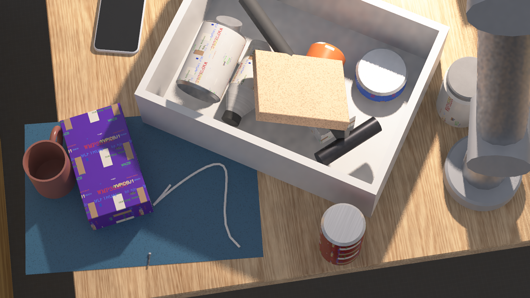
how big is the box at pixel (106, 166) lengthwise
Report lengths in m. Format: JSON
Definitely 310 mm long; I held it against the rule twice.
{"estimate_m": 0.31}
